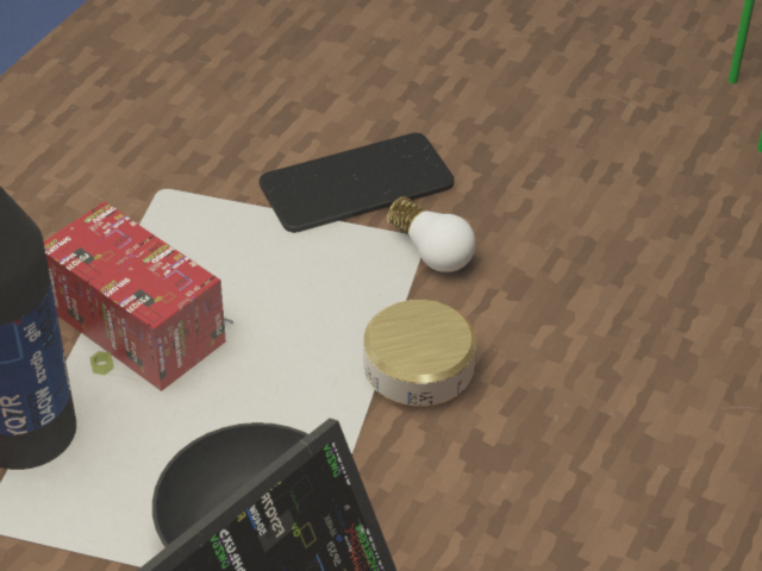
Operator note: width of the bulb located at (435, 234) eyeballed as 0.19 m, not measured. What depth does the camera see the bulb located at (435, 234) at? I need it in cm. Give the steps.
Real size ≈ 3.6 cm
Edge pixels: (416, 246), (448, 214)
Size in the image = sqrt((448 - 416)^2 + (246 - 214)^2) = 45 px
Focal length ≈ 1630 px
Distance = focal length * real size / size in the image = 1630 * 3.6 / 45 = 130.4 cm
